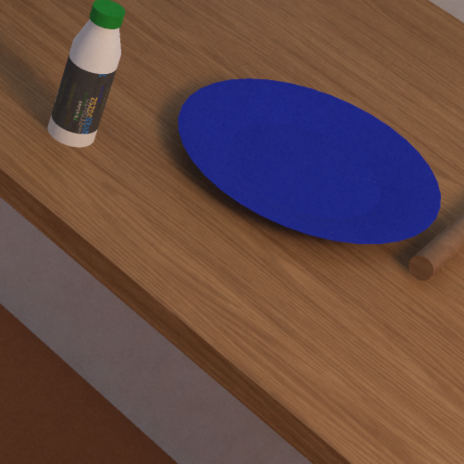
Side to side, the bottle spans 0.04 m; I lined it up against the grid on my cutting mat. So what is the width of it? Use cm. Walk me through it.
Physical size ≈ 4.0 cm (from the question)
Answer: 4.0 cm
